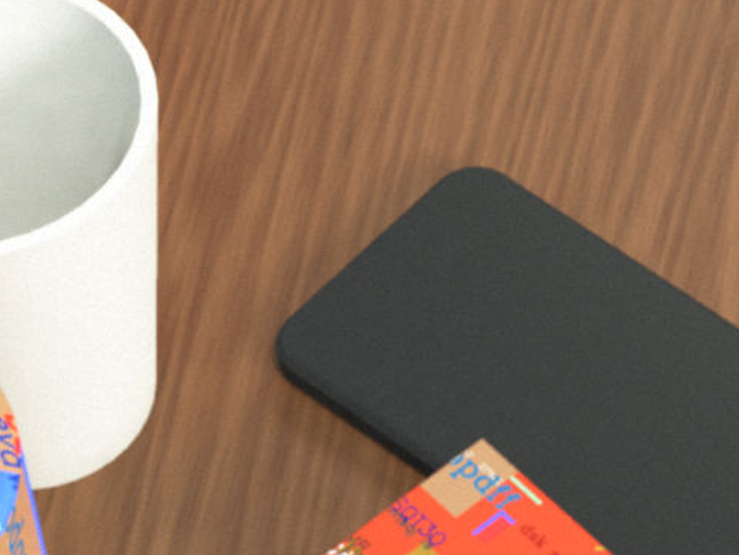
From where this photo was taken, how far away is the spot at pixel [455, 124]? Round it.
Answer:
The distance between the lens and the spot at pixel [455, 124] is 1.3 metres.
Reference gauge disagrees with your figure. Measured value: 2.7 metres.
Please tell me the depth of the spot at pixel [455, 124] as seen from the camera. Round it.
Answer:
The z-distance from the camera to the spot at pixel [455, 124] is 2.7 metres.
